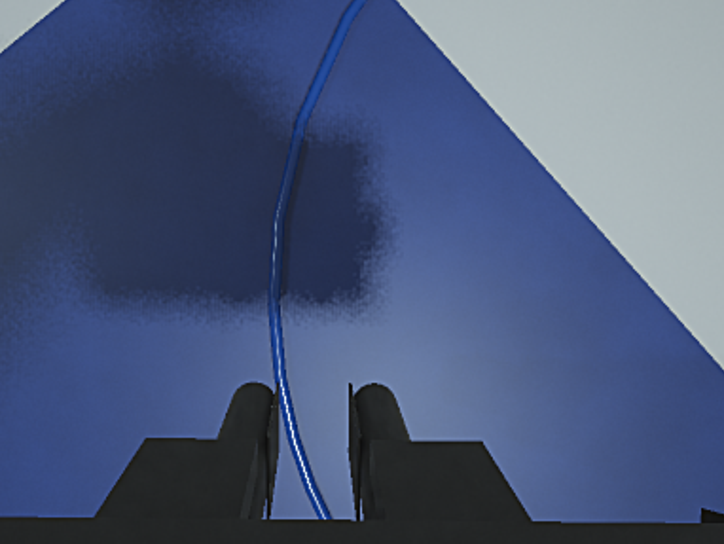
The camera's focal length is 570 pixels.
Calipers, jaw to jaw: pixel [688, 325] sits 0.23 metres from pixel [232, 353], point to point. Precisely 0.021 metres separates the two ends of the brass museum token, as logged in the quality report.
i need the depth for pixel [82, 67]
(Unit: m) 0.272 metres
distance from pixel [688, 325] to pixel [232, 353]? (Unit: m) 0.23 metres
